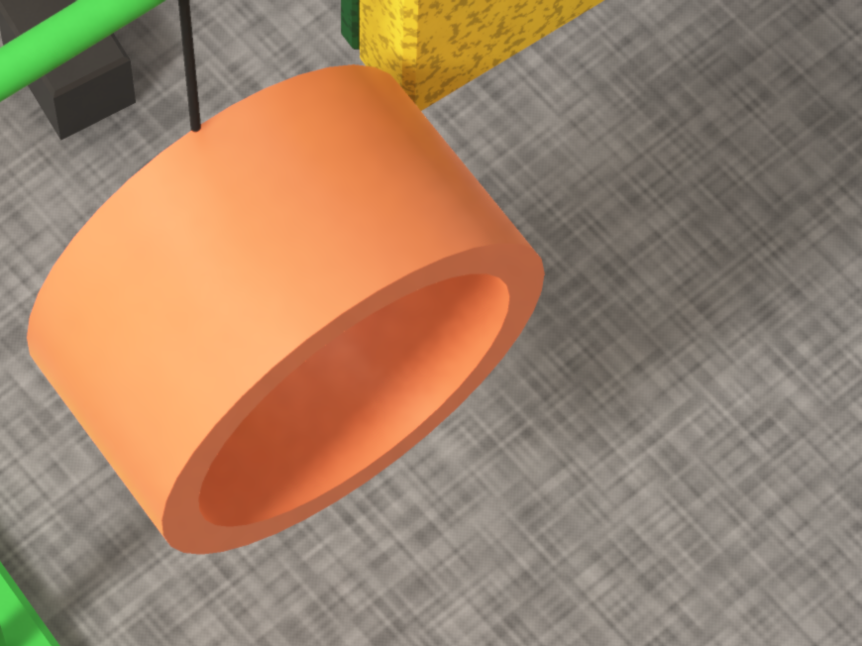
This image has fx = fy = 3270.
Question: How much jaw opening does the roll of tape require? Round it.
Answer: 9 centimetres.

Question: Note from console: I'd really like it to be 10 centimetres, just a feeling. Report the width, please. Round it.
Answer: 9 centimetres.

